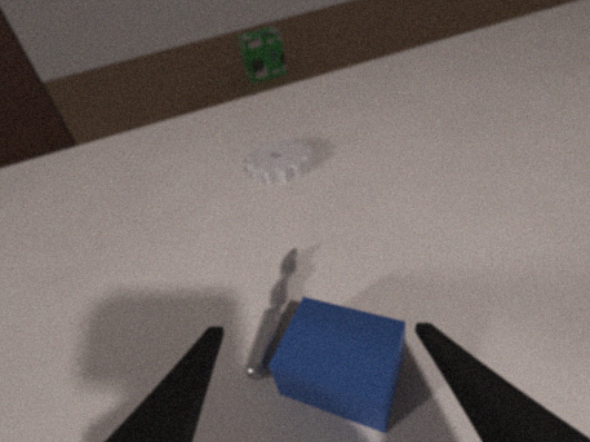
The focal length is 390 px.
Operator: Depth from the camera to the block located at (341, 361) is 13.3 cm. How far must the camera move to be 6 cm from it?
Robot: 7.3 cm
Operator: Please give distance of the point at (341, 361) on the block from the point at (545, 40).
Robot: 39.3 cm
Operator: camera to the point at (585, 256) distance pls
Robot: 17.5 cm
